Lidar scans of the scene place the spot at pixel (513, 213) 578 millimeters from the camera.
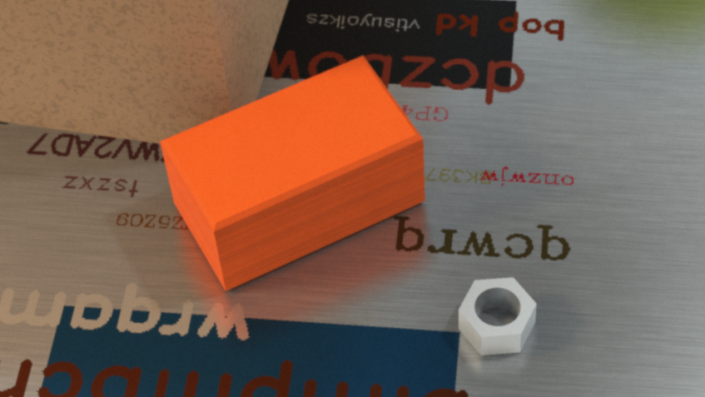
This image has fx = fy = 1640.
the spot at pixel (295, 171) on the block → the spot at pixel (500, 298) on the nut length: 81 millimeters
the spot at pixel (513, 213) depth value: 578 millimeters
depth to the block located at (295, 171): 546 millimeters
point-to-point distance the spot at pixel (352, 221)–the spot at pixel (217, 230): 55 millimeters
